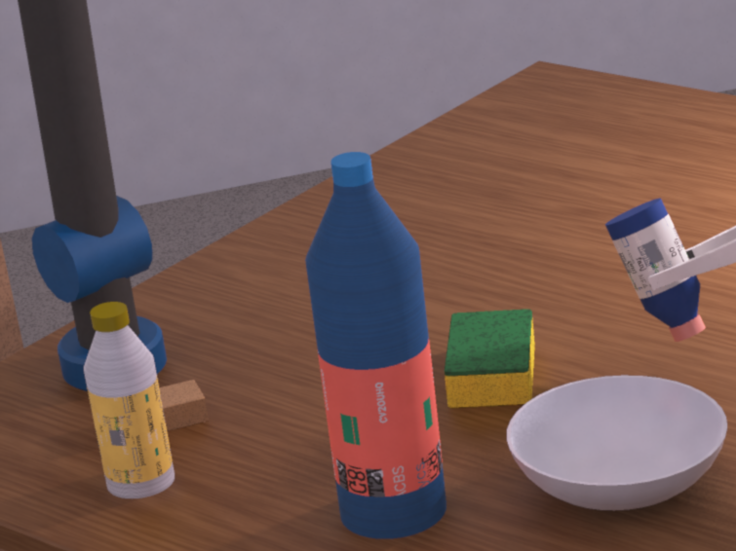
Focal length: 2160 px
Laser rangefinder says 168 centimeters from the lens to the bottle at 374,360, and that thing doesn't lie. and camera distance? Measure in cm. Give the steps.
Depth: about 168.0 cm, as given
No estimate is needed, so the answer is 168.0 cm.
